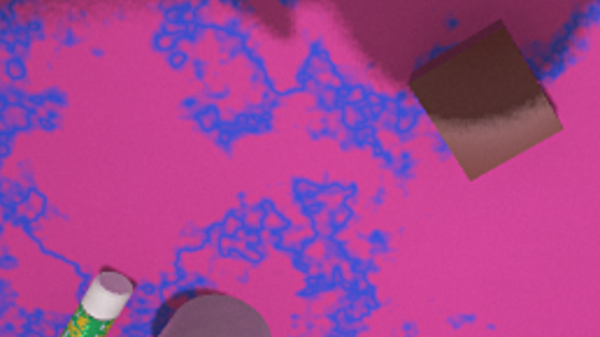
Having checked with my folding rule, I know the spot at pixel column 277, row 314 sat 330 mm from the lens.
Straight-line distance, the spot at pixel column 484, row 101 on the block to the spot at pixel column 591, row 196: 68 mm.
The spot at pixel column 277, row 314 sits 330 mm from the camera.
